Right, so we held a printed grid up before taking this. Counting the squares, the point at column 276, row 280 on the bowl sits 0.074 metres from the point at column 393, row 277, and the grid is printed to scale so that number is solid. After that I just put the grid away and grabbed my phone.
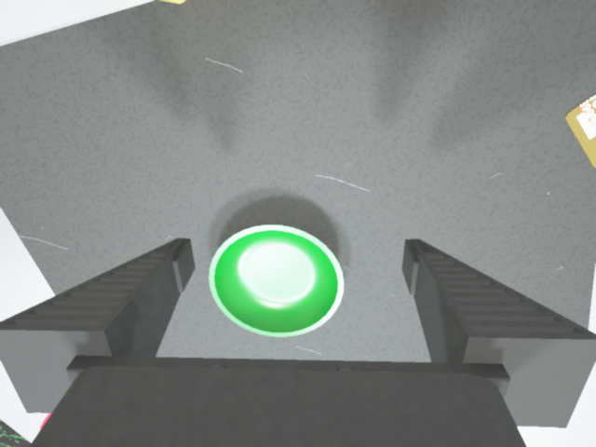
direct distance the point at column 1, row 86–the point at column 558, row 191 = 0.305 metres
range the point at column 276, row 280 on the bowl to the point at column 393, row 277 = 0.074 metres
